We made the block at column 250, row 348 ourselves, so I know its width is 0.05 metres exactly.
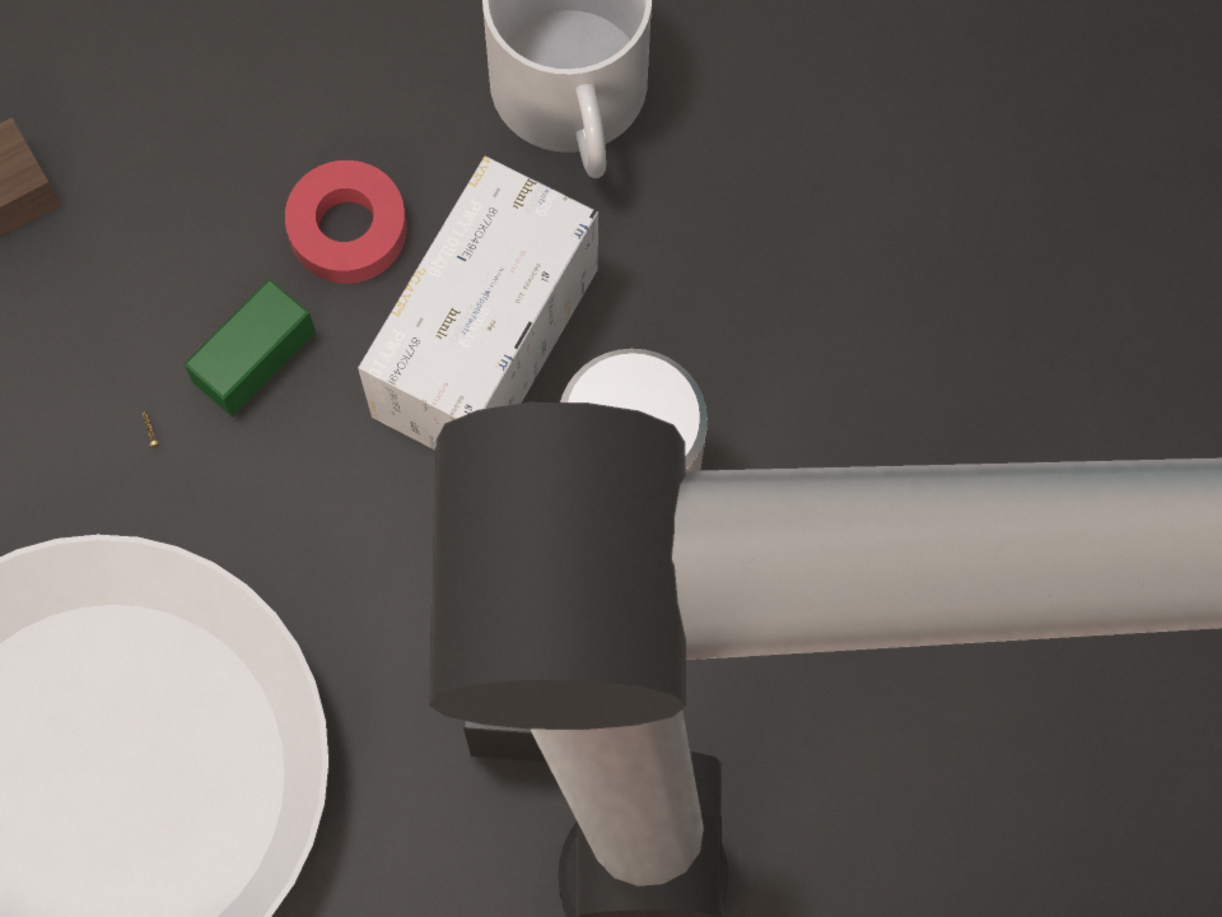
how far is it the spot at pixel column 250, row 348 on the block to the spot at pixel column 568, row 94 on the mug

0.28 metres

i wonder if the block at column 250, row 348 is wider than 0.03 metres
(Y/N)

Y

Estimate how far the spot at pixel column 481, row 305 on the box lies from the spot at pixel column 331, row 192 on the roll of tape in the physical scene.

0.19 metres

